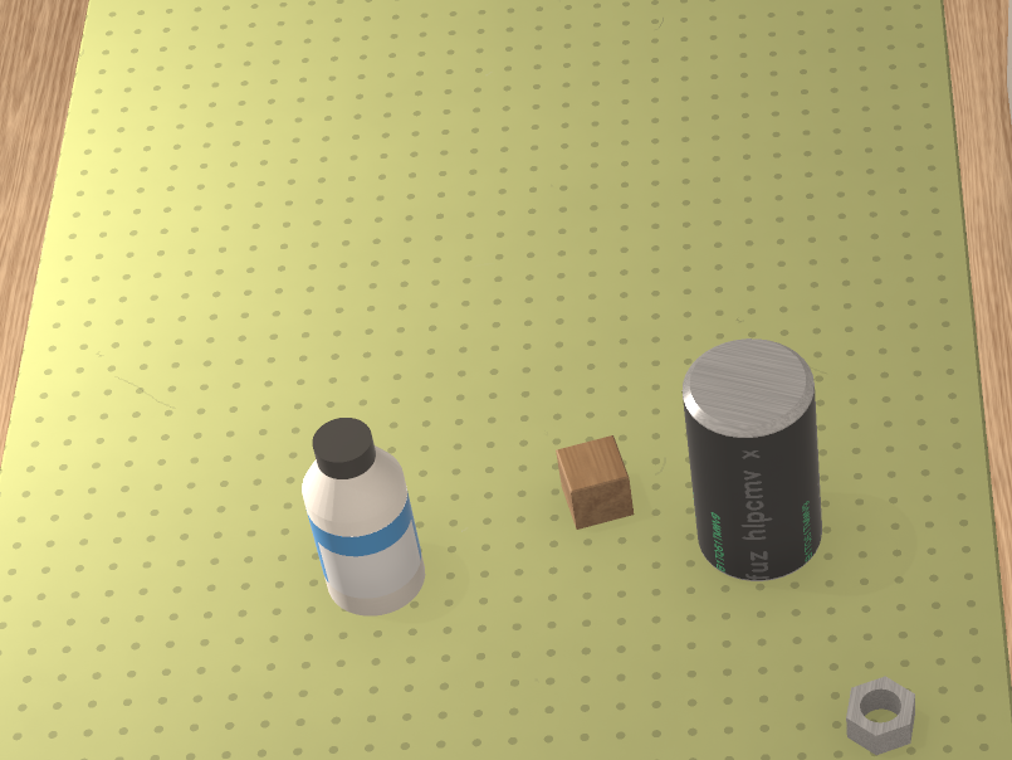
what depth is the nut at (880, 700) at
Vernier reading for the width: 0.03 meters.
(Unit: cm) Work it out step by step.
Physical size ≈ 3.0 cm (your figure)
Opposite edges: (846, 715), (914, 715)
Apparent size = 914 - 846 = 68 px
Focal length ≈ 2850 px
Depth = focal length × physical size / apparent size = 2850 × 3.0 / 68 = 125.7 cm
